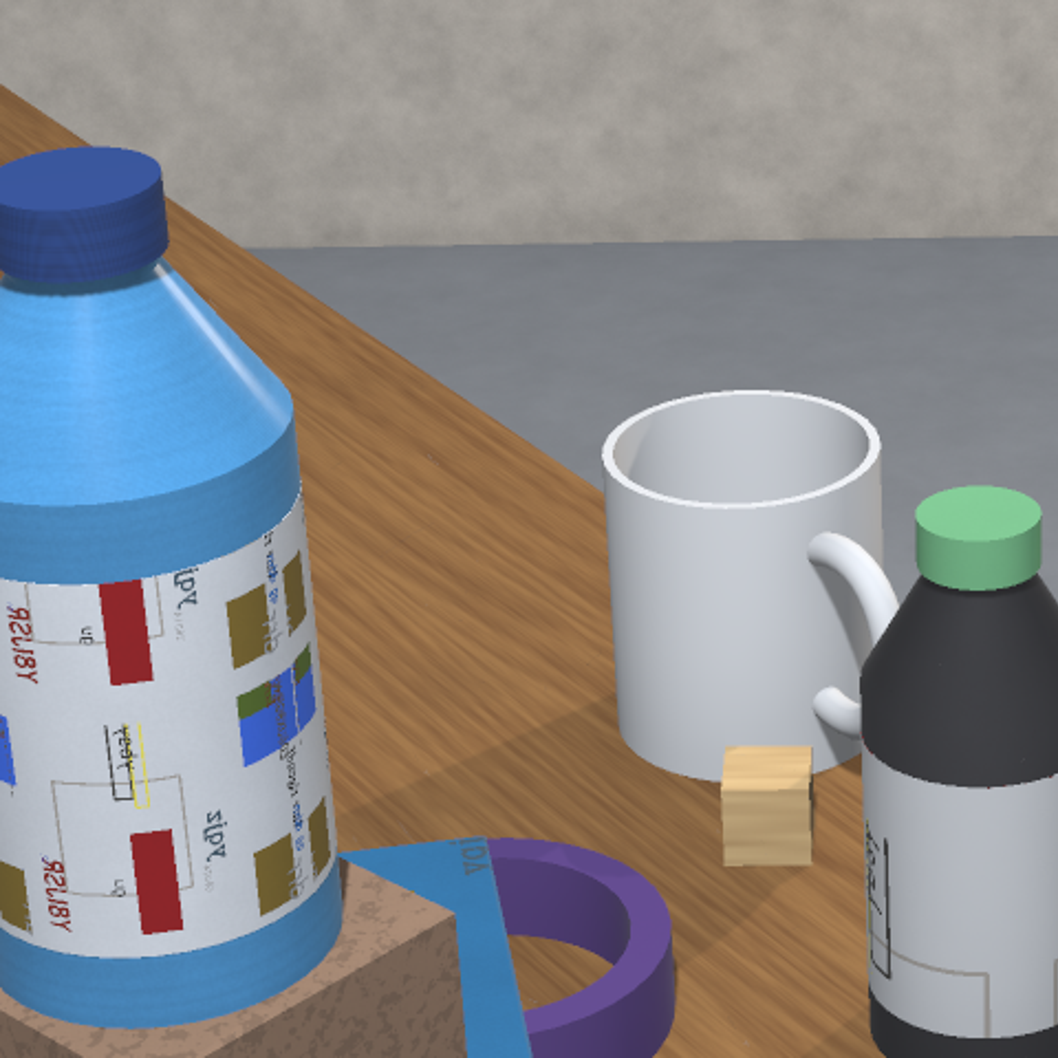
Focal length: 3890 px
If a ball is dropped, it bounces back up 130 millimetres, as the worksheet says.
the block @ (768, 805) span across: 25 millimetres
